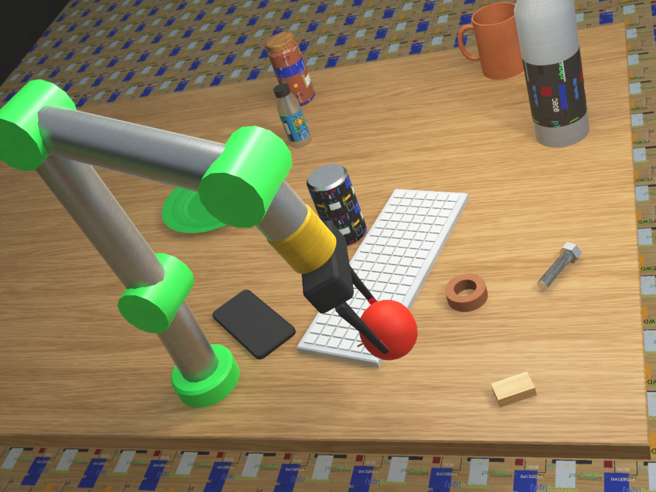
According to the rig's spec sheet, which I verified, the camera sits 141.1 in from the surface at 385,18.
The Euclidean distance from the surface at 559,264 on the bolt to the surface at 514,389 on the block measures 8.8 in.
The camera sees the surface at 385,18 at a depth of 141.1 in.
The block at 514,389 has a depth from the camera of 41.3 in.
